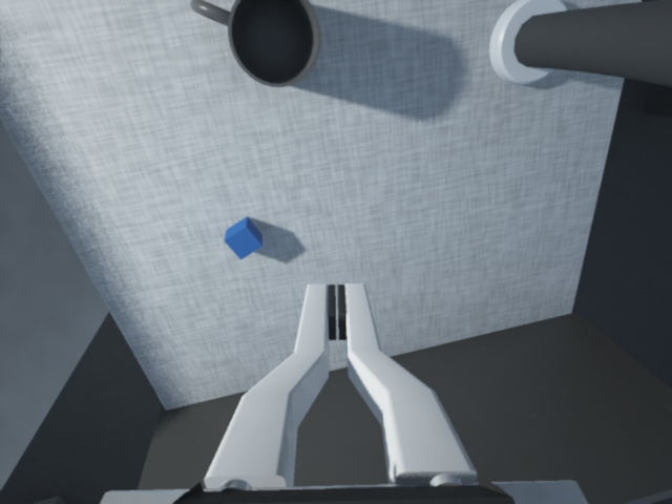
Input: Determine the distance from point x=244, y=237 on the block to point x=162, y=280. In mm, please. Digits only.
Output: 143
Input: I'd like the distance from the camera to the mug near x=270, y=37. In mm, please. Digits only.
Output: 385
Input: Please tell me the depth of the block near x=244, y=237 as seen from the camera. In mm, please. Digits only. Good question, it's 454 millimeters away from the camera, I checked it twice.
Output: 454
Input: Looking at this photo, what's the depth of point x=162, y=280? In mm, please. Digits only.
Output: 499
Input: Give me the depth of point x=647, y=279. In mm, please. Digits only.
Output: 1881
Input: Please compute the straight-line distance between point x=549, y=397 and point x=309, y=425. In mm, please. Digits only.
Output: 357
